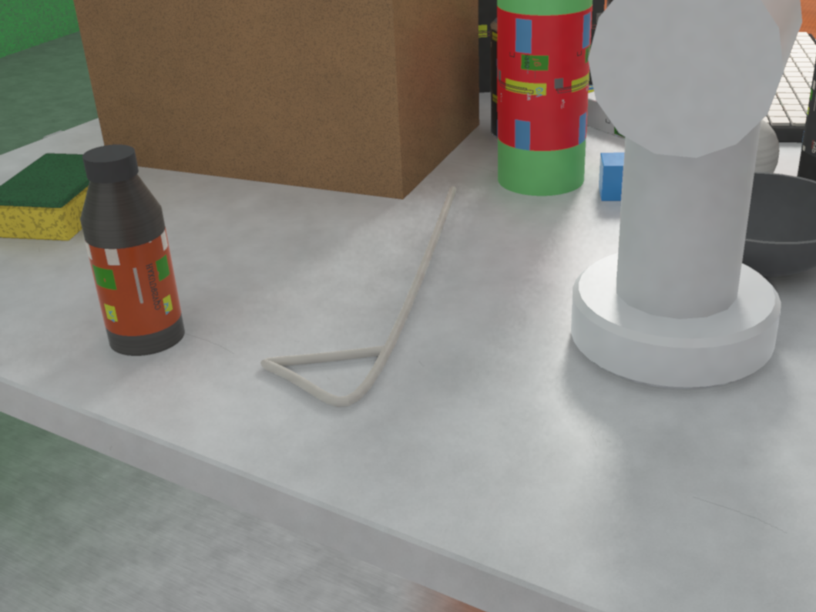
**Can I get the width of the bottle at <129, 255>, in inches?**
1.9 inches

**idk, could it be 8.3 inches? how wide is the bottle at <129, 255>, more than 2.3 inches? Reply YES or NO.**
NO

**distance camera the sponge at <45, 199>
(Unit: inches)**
30.6 inches

